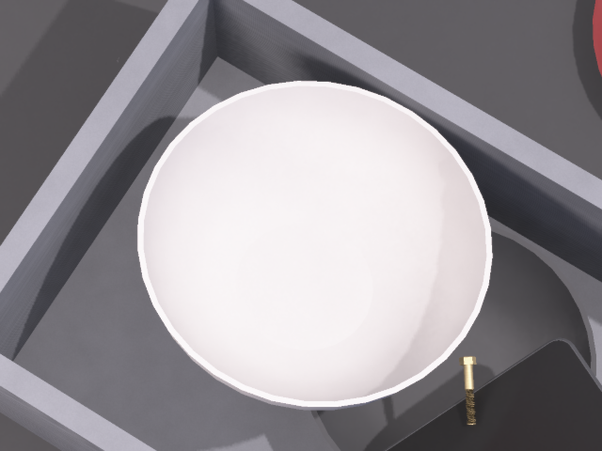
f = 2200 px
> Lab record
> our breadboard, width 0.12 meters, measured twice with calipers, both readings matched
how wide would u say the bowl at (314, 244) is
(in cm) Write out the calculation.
Depth ≈ 115.1 cm
Edges: (169, 331), (460, 157)
Apparent size = √((460 − 169)² + (331 − 157)²) = 339 px
True size = depth × apparent size ÷ focal length = 115.1 × 339 ÷ 2200 = 17.7 cm
